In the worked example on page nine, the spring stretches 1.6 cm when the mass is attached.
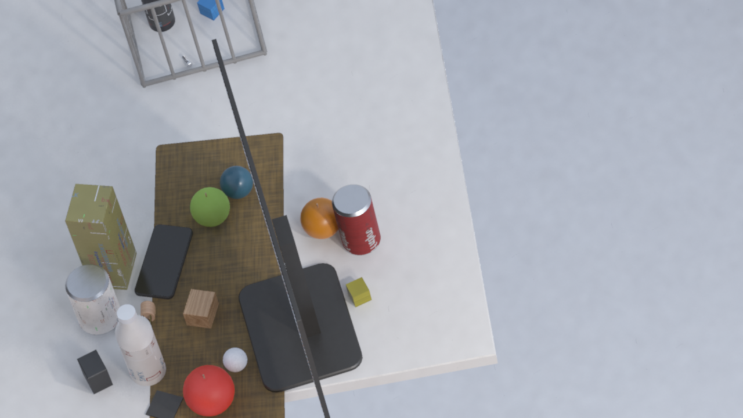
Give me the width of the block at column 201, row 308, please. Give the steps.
Distance from the camera: about 522.7 cm
Edges: (186, 304), (215, 313)
Apparent size = sqrt((215 - 186)^2 + (313 - 304)^2) = 30 px
Focal length: about 3150 px
True size = distance from the camera * apparent size / focal length = 522.7 * 30 / 3150 = 5.0 cm
